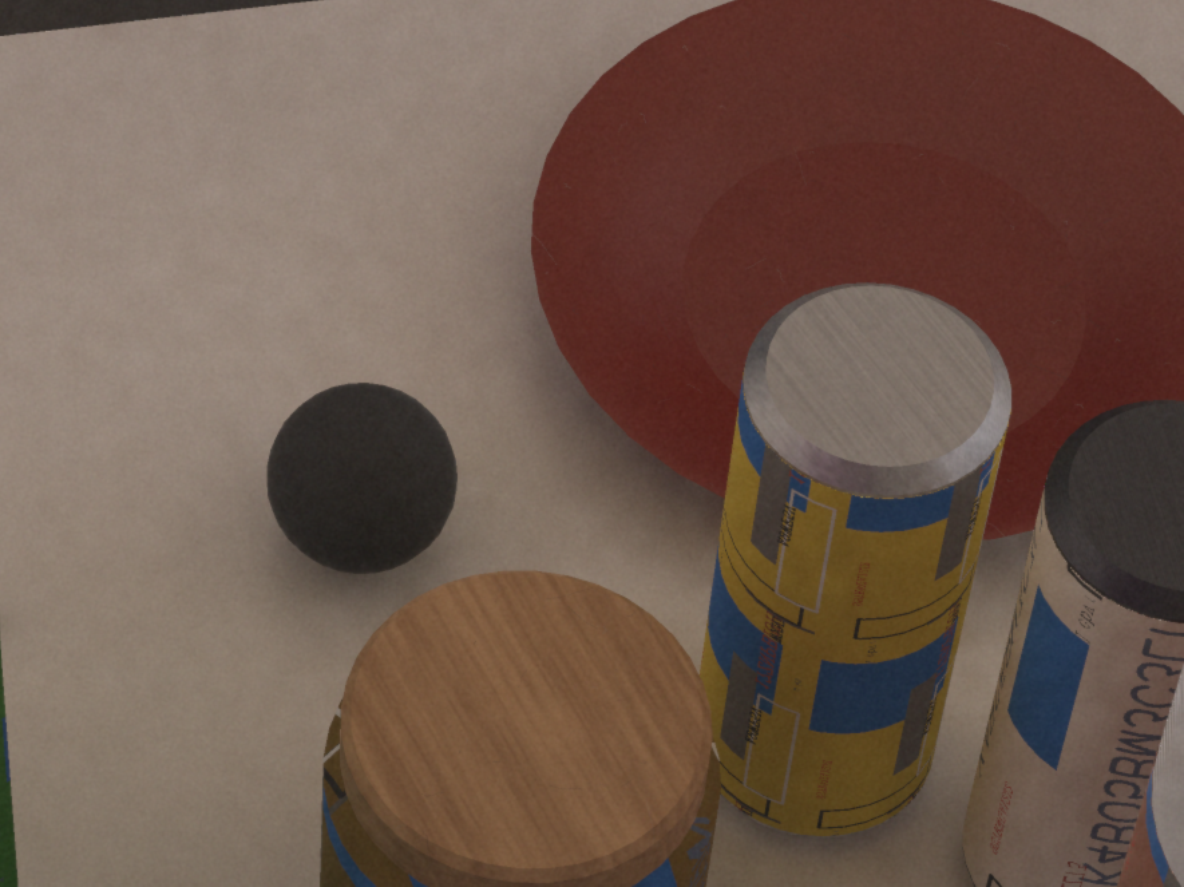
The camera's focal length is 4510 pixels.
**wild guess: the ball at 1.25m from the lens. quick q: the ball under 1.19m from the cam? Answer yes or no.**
yes

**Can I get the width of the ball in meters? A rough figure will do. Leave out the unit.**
0.04

